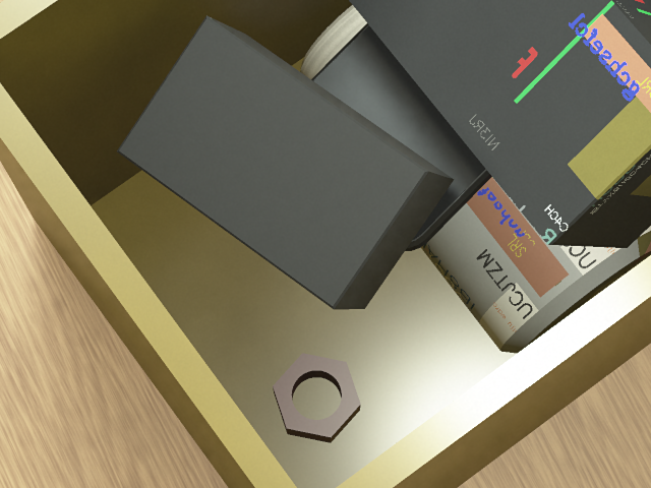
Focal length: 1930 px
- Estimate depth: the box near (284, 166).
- 64.7 centimeters.
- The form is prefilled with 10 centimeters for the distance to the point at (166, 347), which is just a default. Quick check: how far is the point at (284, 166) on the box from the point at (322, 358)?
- 16.8 centimeters.
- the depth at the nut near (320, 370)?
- 79.6 centimeters.
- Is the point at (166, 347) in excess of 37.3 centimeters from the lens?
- Yep.
